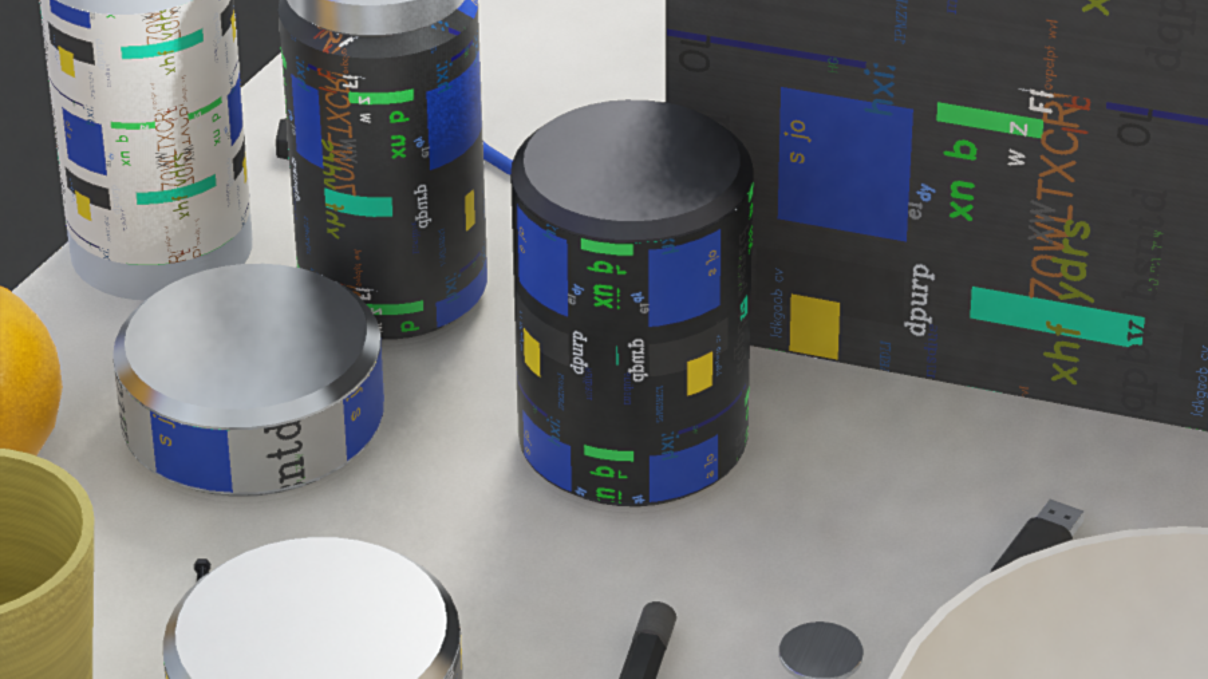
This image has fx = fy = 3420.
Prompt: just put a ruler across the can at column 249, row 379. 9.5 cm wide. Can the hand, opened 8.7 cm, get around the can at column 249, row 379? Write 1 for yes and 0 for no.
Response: 0

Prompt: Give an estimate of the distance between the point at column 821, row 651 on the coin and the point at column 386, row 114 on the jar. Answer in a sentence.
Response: As the crow flies, the point at column 821, row 651 on the coin to the point at column 386, row 114 on the jar is 25.4 cm.

